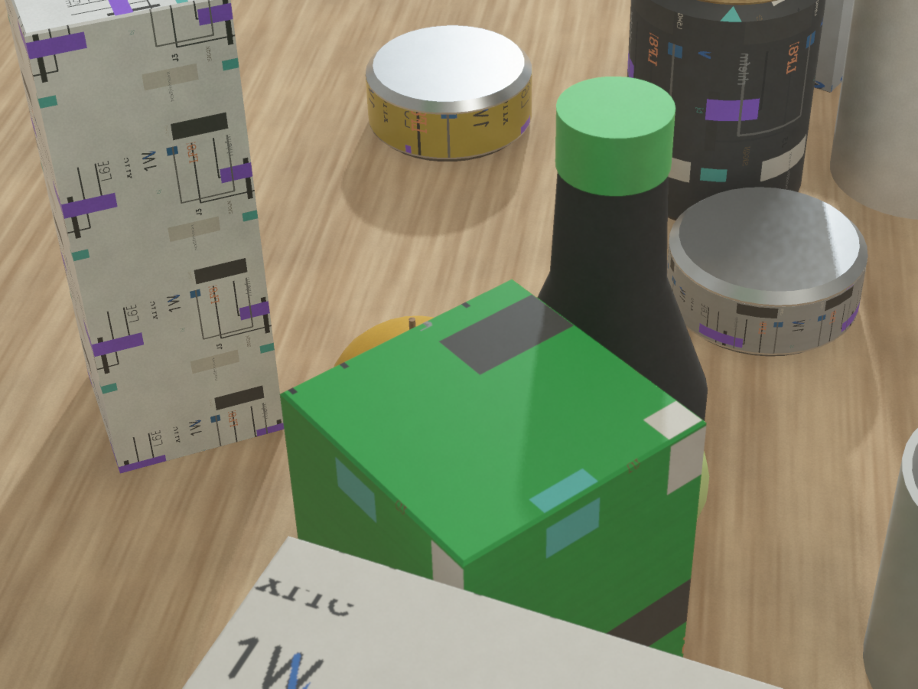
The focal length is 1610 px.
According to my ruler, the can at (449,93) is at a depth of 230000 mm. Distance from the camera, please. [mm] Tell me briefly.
About 793 mm, going by the photo. Is 230000 mm a typo?
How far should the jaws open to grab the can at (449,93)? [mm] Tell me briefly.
I'd put it at 83 mm.
